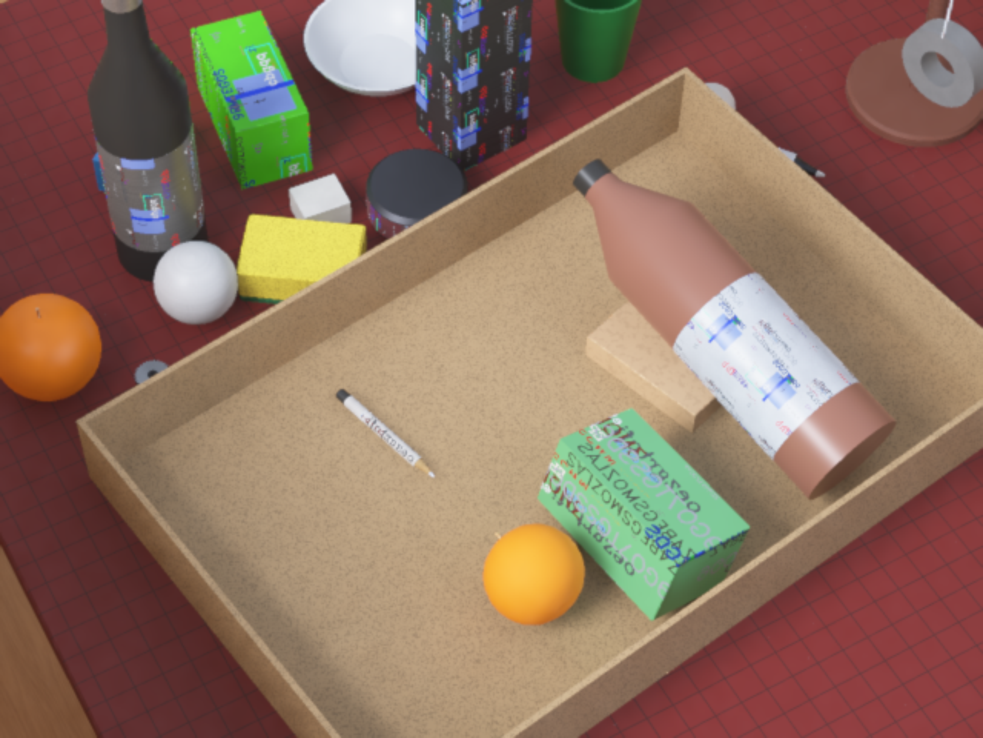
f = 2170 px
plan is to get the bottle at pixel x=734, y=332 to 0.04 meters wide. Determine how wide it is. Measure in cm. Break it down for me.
Depth: about 165.6 cm
Edge pixels: (679, 355), (763, 278)
Size in pixels = sqrt((763 - 679)^2 + (355 - 278)^2) = 114 px
Actual size = depth * size in pixels / focal length = 165.6 * 114 / 2170 = 8.7 cm
